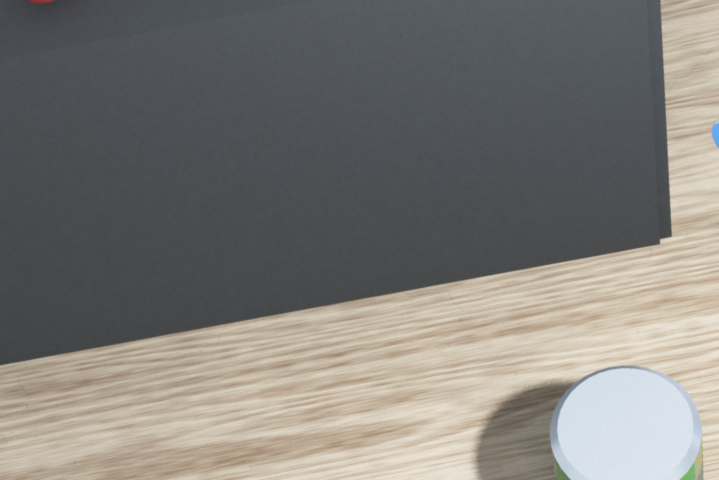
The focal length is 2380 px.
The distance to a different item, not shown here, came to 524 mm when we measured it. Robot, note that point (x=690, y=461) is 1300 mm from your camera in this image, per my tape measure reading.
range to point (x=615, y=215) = 1488 mm
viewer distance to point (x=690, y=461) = 1300 mm
